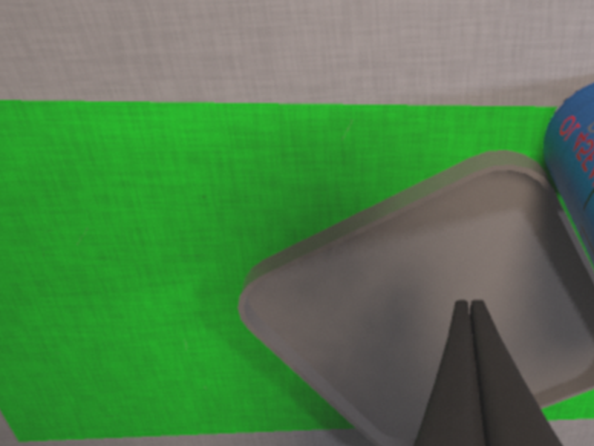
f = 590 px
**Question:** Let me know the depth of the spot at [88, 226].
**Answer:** 0.276 metres

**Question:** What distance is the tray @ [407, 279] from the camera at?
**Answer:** 0.274 metres

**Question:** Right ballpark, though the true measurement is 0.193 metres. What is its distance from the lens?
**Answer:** 0.193 metres

